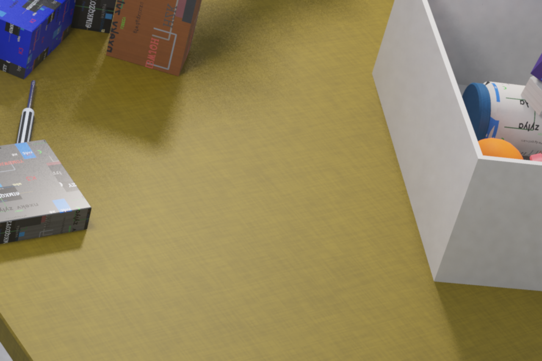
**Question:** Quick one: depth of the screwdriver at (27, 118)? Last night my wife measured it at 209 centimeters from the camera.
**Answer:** 209 centimeters

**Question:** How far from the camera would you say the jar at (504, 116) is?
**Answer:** Approximately 221 centimeters

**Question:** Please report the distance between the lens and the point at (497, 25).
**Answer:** Approximately 233 centimeters

